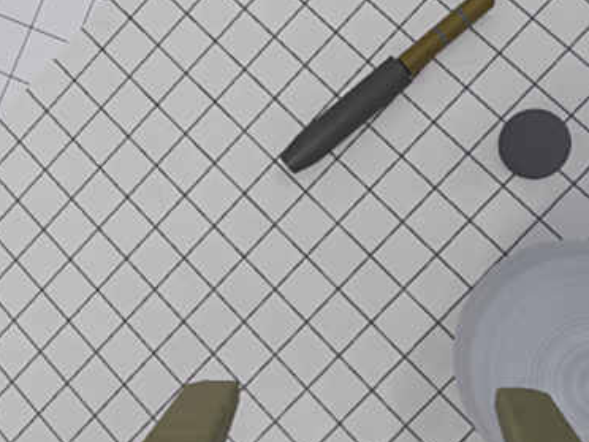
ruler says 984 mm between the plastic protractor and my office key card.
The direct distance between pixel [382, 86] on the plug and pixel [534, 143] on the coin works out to 42 mm.
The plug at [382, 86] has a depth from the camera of 148 mm.
